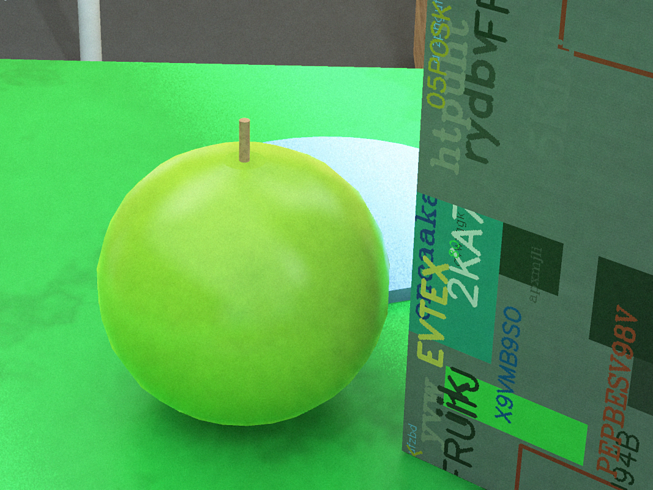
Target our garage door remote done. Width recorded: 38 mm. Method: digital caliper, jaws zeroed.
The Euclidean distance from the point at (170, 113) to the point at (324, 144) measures 61 mm.
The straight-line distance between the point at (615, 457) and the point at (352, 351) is 65 mm.
